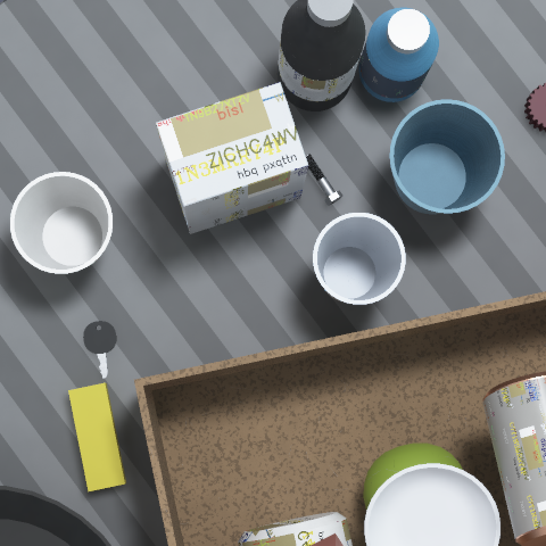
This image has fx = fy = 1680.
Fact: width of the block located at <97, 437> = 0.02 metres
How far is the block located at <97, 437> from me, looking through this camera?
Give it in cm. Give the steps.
Actual size ≈ 2.0 cm (your figure)
Edges: (79, 440), (114, 433)
Size in the image = √((114 - 79)² + (440 - 433)²) = 36 px
Distance from the camera = focal length × actual size / size in the image = 1680 × 2.0 / 36 = 93.3 cm
